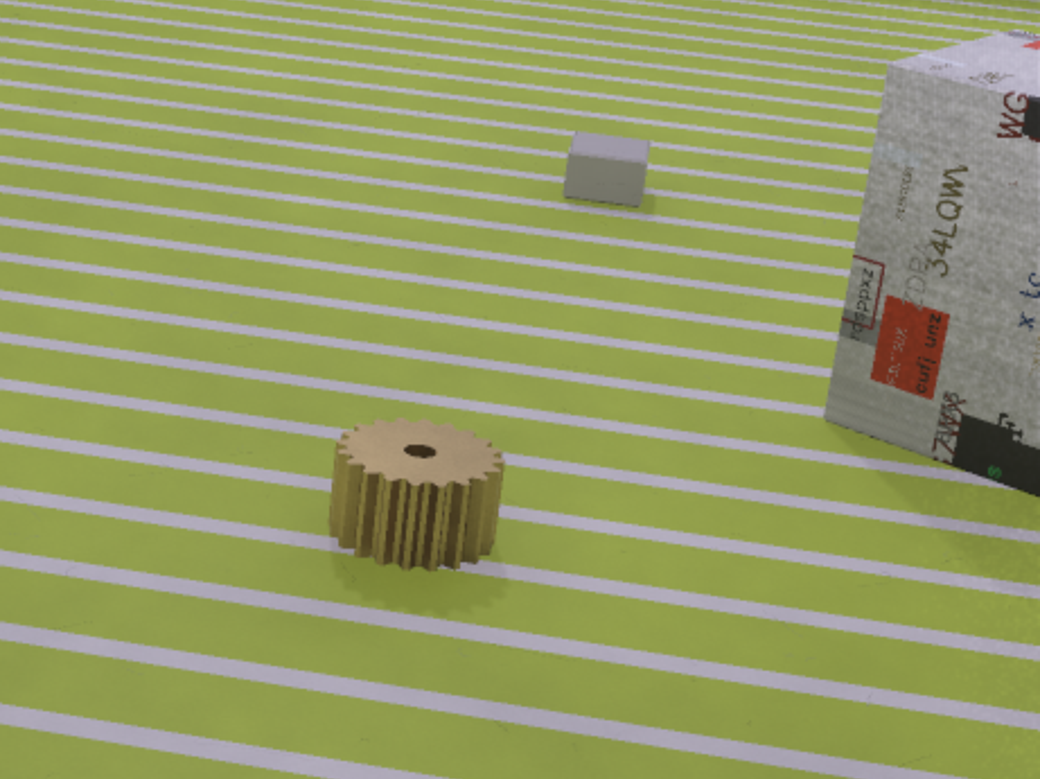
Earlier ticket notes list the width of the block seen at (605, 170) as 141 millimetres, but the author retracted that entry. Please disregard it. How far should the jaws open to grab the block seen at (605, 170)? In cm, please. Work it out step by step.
Distance from the camera ≈ 71.2 cm
Opposite edges: (566, 164), (645, 174)
Apparent size = √((645 − 566)² + (174 − 164)²) = 80 px
Focal length ≈ 2300 px
Physical size = distance from the camera × apparent size ÷ focal length = 71.2 × 80 ÷ 2300 = 2.5 cm
